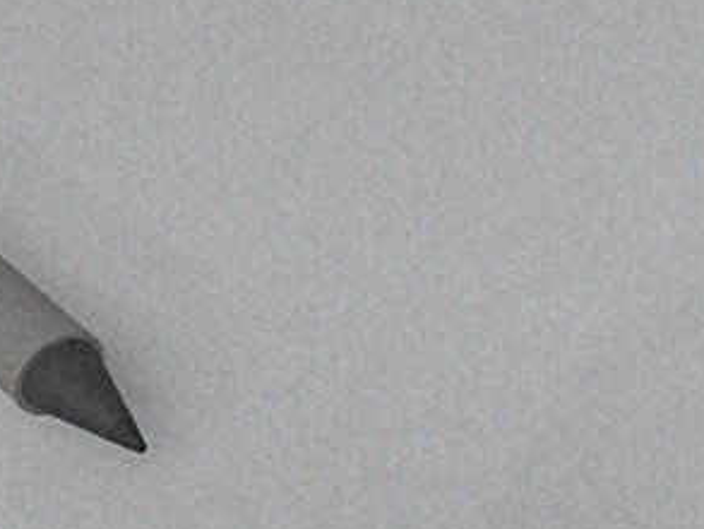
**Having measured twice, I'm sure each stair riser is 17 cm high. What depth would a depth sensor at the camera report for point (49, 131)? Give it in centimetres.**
About 23 cm.

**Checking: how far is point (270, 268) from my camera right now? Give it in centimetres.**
It's 19 cm away.

